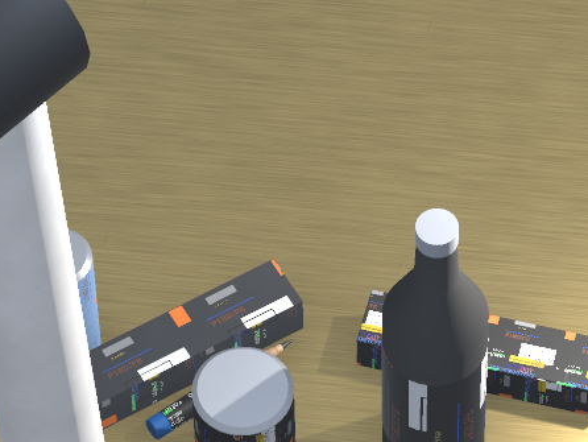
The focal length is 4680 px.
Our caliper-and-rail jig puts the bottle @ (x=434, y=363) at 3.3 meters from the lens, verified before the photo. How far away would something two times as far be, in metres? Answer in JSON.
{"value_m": 6.6}
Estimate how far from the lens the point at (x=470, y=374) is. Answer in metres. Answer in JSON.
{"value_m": 3.33}
